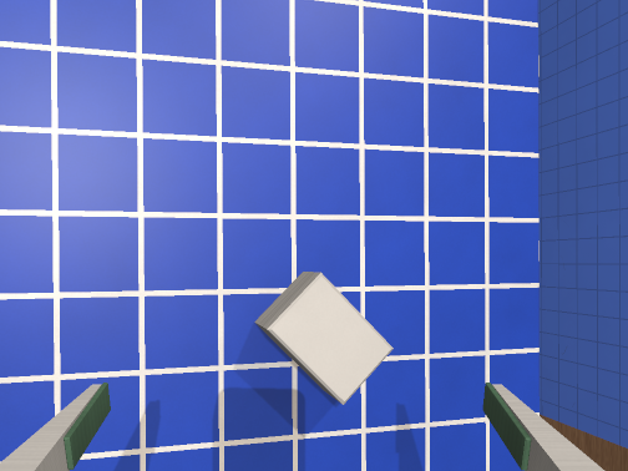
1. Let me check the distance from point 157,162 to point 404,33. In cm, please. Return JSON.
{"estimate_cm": 13.2}
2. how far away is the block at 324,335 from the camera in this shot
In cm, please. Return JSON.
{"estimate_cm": 21.1}
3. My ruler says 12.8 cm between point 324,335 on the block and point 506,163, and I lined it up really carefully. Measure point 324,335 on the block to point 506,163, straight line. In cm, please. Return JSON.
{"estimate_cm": 12.8}
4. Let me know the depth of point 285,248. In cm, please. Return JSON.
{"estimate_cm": 22.5}
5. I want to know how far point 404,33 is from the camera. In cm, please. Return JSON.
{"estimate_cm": 24.7}
